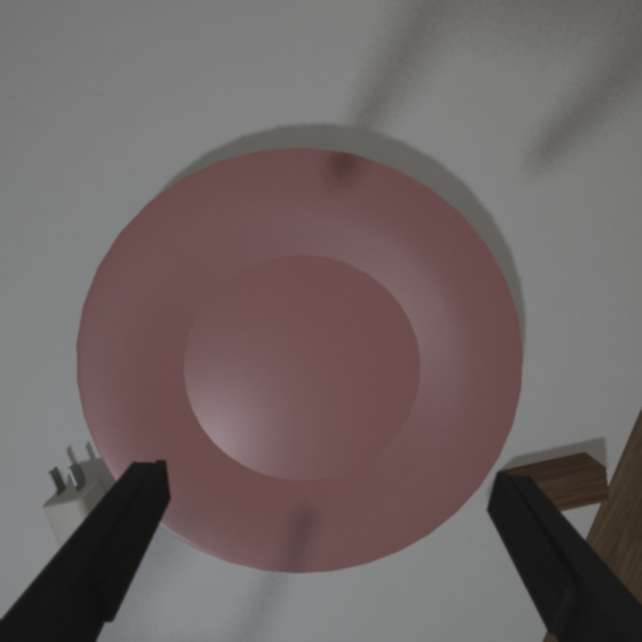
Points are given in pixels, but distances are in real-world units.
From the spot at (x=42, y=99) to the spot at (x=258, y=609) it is 350 mm.
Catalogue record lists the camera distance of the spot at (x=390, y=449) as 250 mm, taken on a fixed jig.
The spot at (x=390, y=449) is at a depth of 250 mm.
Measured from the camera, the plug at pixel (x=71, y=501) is 231 mm away.
